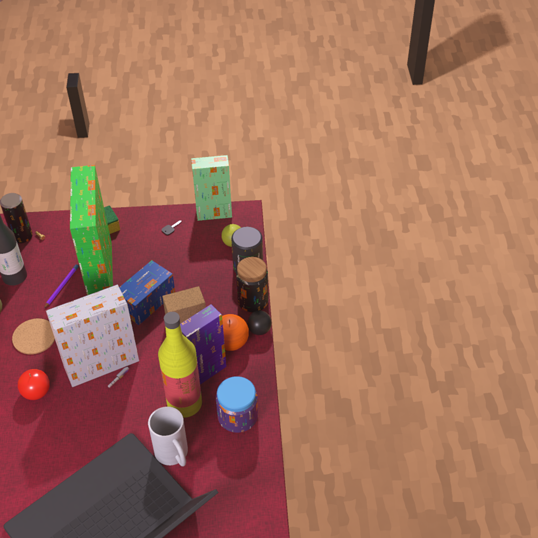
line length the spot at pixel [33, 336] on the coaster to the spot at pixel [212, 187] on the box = 0.6 m
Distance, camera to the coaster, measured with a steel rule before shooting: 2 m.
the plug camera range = 1.9 m
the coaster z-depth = 2 m
